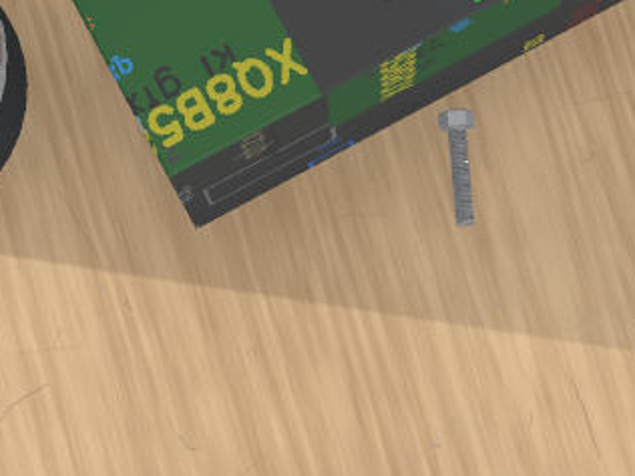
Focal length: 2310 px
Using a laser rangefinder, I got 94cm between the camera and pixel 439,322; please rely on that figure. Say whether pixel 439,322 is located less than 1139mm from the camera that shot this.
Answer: Yes.
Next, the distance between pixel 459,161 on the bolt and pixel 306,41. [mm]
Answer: About 134mm.
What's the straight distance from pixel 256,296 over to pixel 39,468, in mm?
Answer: About 112mm.
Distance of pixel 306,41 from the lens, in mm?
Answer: About 827mm.
